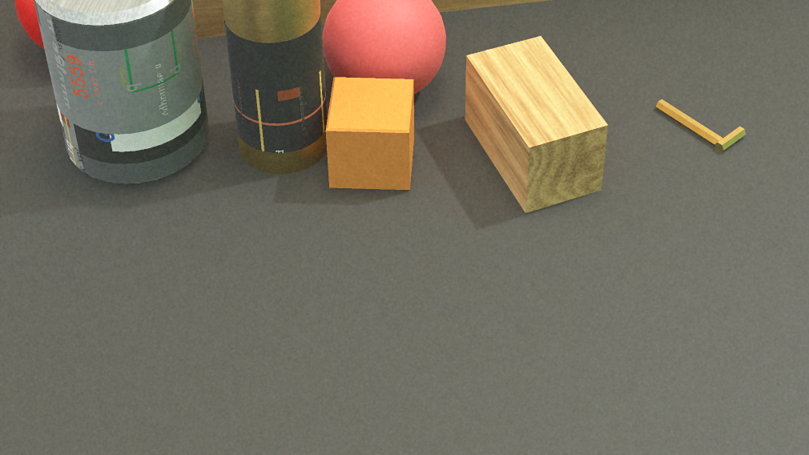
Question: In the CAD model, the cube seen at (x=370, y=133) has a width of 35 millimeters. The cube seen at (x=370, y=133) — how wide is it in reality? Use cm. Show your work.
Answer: Physical size: about 3.5 cm, as given
So the width is 3.5 cm.
